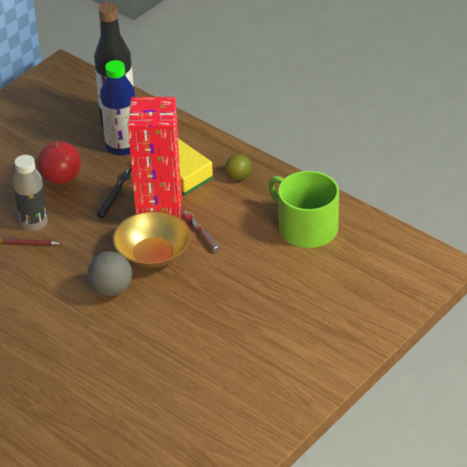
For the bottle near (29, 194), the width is 0.04 meters.
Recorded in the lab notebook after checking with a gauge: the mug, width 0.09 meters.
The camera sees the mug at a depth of 2.56 meters.
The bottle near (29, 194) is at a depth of 2.5 meters.
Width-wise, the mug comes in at 0.09 meters.
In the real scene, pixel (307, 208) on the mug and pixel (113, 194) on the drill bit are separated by 0.31 meters, point to point.
